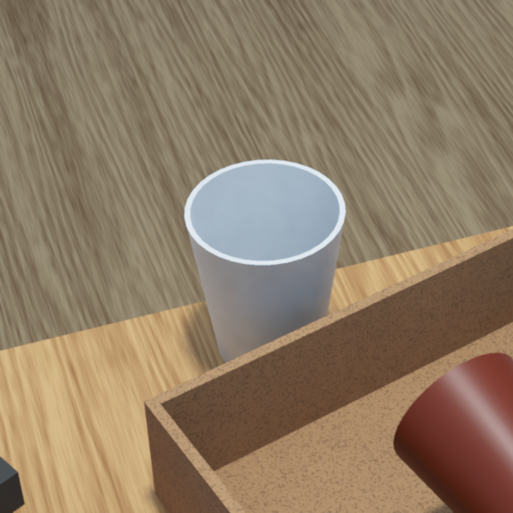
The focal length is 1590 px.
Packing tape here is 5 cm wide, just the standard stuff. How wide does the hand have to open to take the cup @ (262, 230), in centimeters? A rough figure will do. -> Close to 8 cm.
